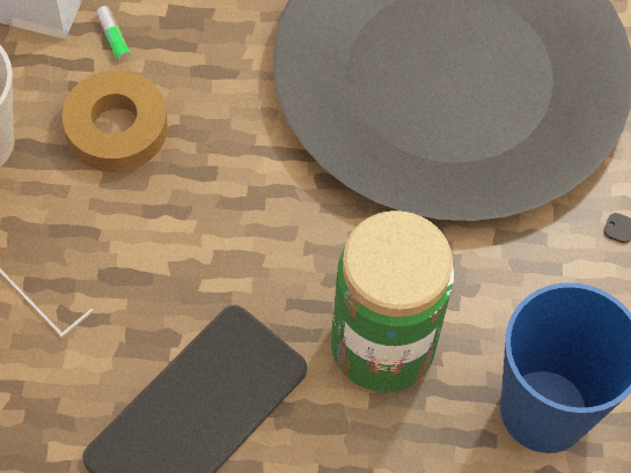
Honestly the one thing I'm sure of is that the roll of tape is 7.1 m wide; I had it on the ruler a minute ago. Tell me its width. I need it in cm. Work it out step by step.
7.1 m can't be right, so I'll go by the picture.
Depth ≈ 101.6 cm
Edge pixels: (65, 133), (165, 108)
Apparent span = √((165 − 65)² + (133 − 108)²) = 103 px
Focal length ≈ 1480 px
Actual span = depth × apparent span ÷ focal length = 101.6 × 103 ÷ 1480 = 7.1 cm
